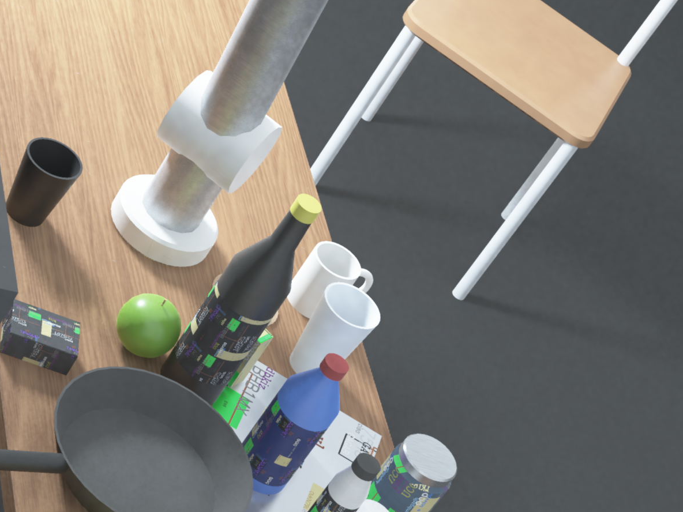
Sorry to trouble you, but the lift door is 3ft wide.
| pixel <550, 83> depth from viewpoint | 13ft. |
